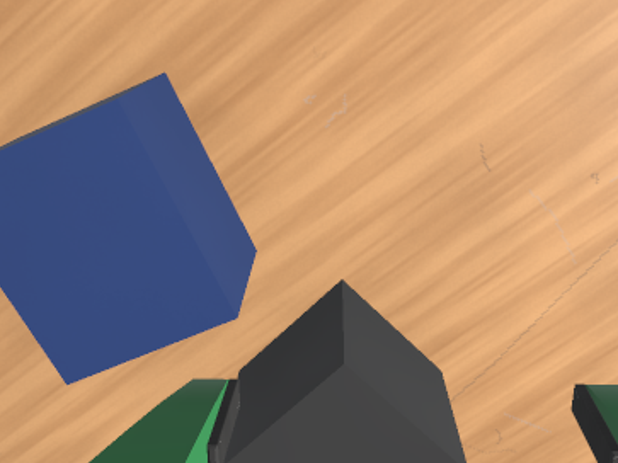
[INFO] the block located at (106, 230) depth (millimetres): 147
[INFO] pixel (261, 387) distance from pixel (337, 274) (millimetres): 39
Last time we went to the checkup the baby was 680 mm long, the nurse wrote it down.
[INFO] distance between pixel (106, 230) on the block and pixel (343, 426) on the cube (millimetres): 72
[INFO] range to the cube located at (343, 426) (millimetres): 159
